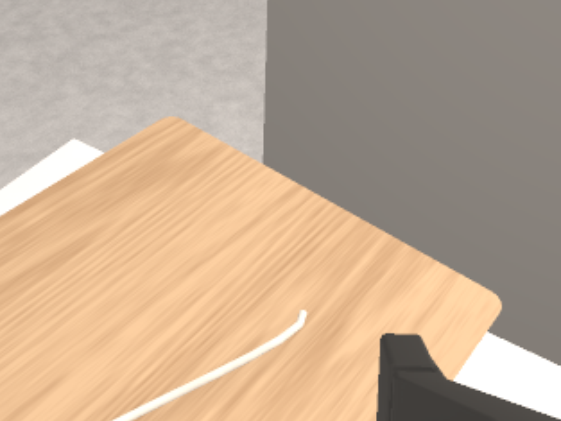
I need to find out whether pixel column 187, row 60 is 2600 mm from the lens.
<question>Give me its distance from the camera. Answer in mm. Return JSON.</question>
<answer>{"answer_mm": 2312}</answer>
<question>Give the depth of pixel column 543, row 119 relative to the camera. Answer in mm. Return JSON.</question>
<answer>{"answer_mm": 688}</answer>
